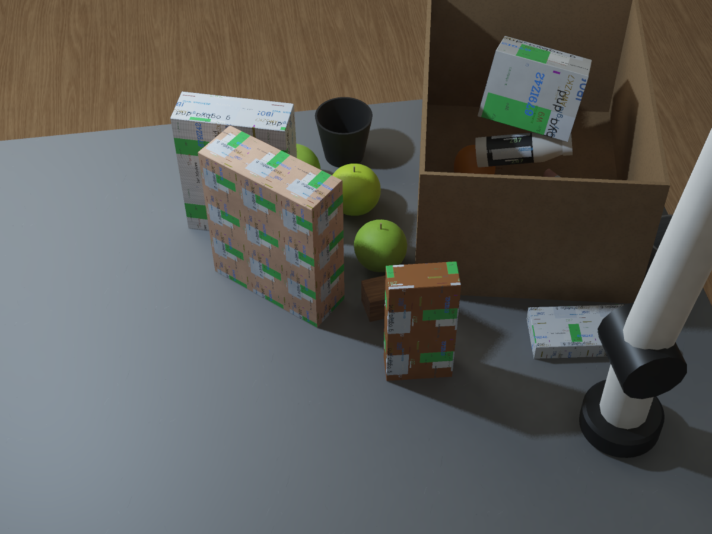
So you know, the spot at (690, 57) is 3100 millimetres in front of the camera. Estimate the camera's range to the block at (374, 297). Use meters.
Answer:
1.56 m from the camera.
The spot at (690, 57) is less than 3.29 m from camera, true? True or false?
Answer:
True
